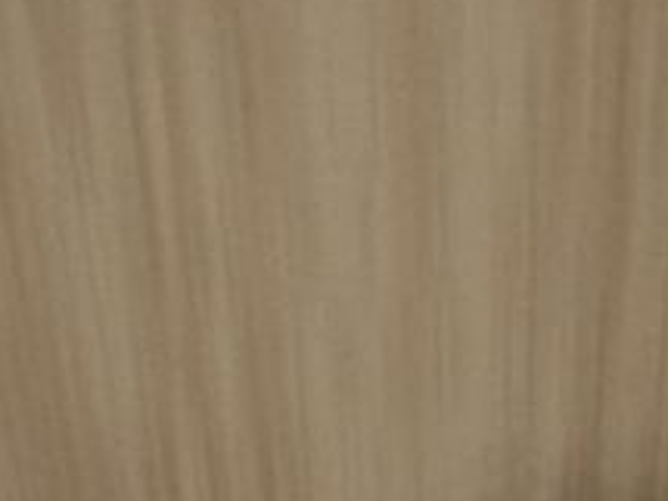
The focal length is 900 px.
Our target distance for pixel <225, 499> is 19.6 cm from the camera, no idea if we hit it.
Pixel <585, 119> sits 11.4 cm from the camera.
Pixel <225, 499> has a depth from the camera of 13 cm.
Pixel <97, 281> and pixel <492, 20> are 6.1 cm apart.
